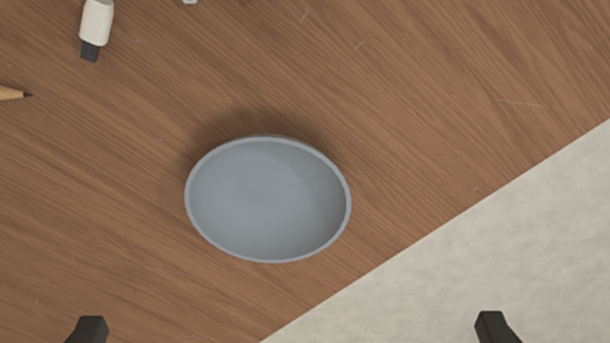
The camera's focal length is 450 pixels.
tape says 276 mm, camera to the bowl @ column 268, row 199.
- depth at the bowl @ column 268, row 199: 276 mm
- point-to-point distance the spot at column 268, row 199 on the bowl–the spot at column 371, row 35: 115 mm
